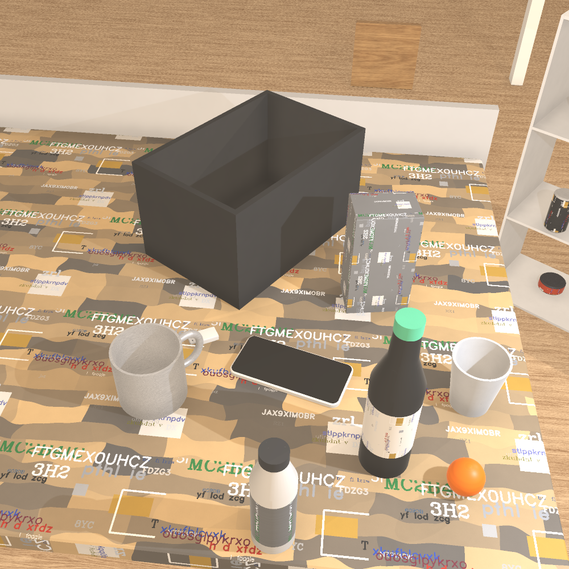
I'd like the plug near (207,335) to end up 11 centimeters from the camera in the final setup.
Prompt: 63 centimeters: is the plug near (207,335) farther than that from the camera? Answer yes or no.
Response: yes

